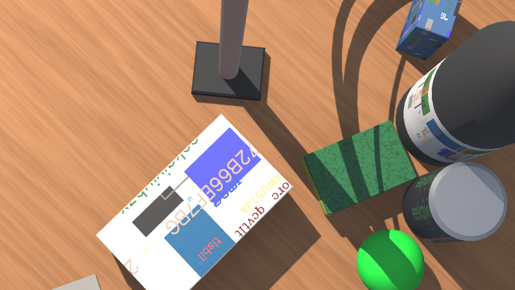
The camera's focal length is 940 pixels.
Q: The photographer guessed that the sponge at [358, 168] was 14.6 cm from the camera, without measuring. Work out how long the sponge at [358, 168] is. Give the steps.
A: Distance ≈ 88.5 cm
Endpoints: (312, 187), (404, 148)
Apparent span = √((404 - 312)² + (187 - 148)²) = 100 px
Physical span = distance · apparent span / focal length = 88.5 · 100 / 940 = 9.4 cm
